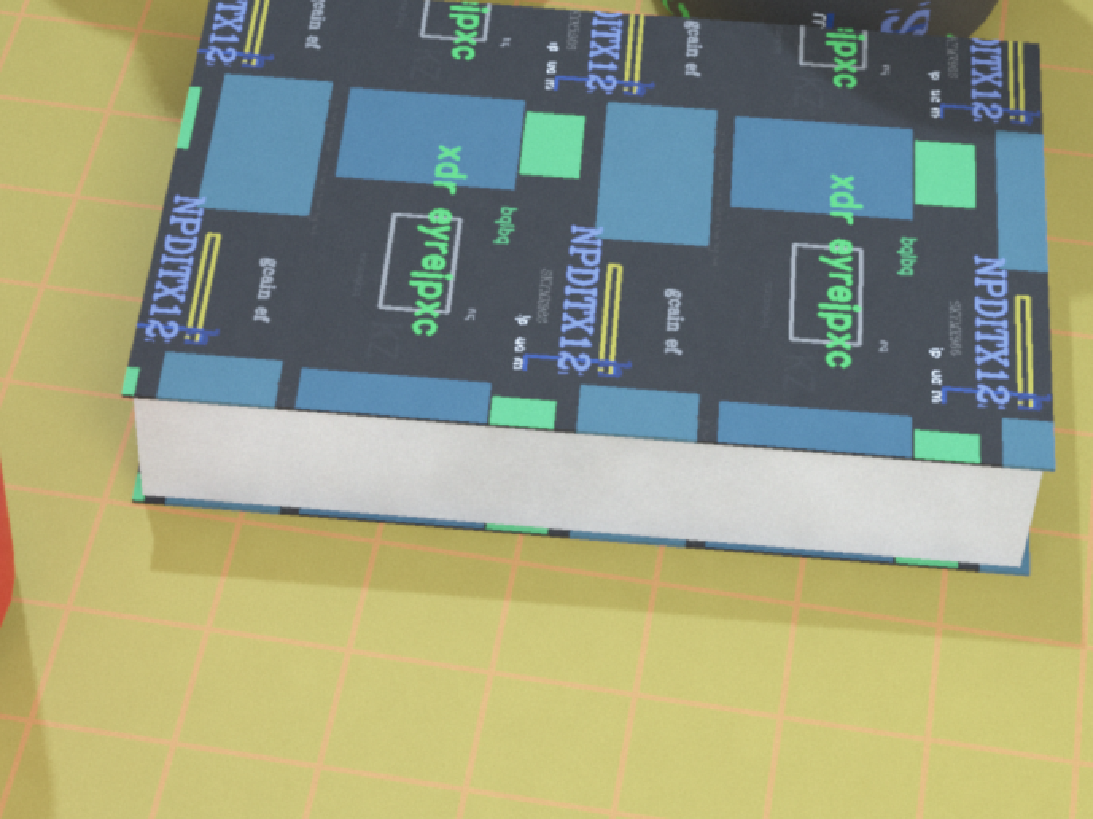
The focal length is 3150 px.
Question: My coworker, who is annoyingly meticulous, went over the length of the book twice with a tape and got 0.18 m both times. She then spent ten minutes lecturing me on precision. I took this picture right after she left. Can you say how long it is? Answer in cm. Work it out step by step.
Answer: True size ≈ 18.0 cm (your figure)
No estimate is needed, so the answer is 18.0 cm.
